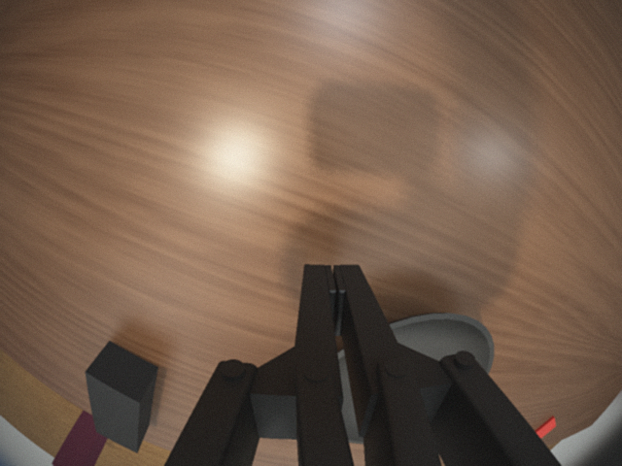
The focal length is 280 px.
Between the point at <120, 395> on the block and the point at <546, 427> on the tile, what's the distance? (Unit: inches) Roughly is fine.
roughly 18 inches
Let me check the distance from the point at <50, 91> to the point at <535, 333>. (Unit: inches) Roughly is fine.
roughly 13 inches
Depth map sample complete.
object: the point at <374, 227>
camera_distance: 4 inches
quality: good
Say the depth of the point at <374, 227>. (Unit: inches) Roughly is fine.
4 inches
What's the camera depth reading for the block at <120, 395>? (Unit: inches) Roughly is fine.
roughly 4 inches
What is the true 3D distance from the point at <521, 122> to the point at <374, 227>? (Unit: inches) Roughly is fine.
roughly 3 inches
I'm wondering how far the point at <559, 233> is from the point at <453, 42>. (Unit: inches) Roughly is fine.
roughly 4 inches
